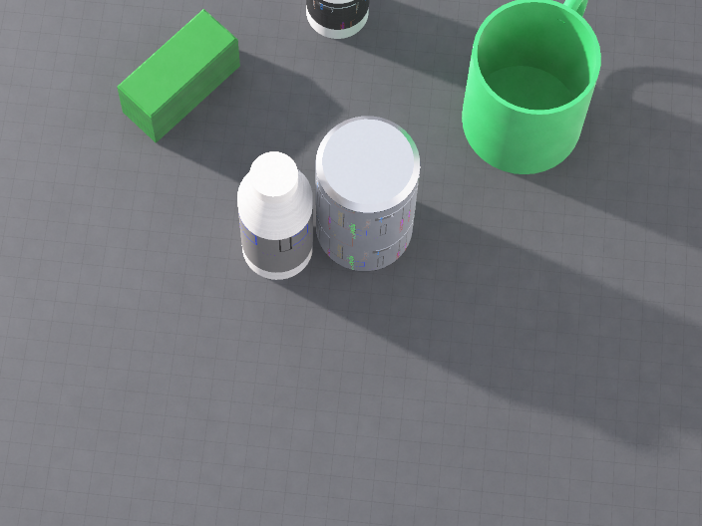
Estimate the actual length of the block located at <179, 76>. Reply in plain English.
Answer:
Approximately 0.3 feet.
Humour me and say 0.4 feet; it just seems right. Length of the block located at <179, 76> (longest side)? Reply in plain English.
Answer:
Probably 0.3 feet.
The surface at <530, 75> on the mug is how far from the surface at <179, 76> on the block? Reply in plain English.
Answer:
I get 0.8 feet.
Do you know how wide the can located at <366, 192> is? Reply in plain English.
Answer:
The can located at <366, 192>: about 0.2 feet.
